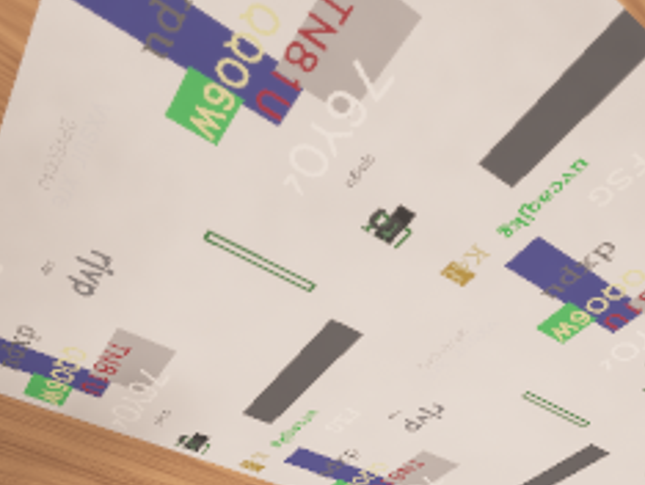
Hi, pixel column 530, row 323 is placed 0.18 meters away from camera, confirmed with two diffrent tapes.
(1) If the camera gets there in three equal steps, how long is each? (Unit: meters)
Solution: 0.06
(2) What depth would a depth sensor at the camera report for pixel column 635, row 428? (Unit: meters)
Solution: 0.214
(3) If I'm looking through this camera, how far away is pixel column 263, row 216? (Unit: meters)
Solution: 0.158
